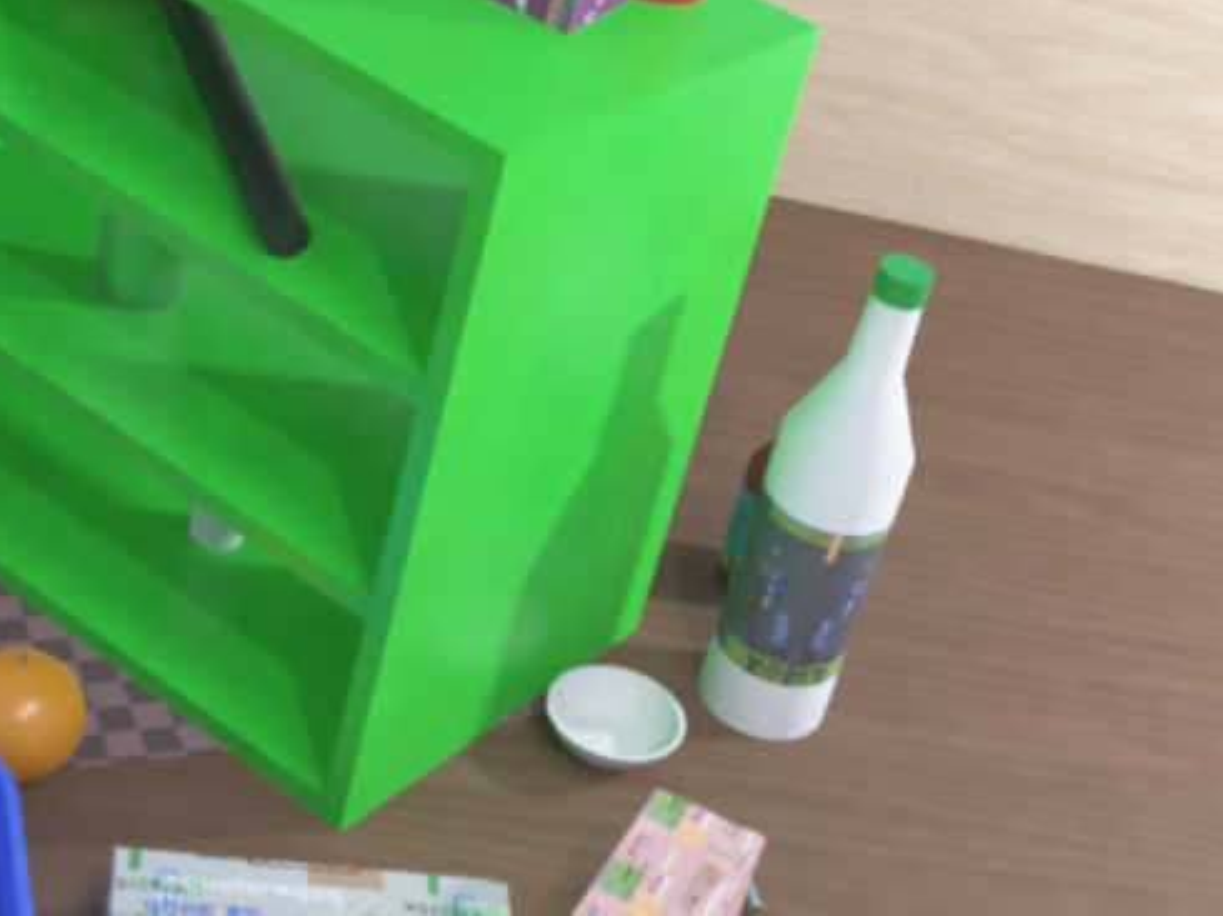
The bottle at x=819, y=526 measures 0.07 metres across.
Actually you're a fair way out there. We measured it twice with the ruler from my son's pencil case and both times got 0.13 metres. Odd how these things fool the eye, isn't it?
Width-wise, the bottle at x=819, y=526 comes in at 0.13 metres.
